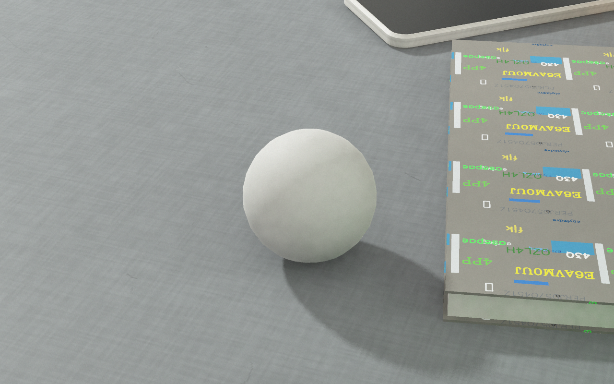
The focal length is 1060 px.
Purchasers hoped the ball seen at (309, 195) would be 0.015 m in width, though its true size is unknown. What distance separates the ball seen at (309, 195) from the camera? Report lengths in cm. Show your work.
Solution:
Physical span ≈ 4.7 cm
Opposite edges: (242, 195), (376, 195)
Span in pixels = 376 - 242 = 134 px
Depth = focal length · physical span / span in pixels = 1060 · 4.7 / 134 = 37.2 cm
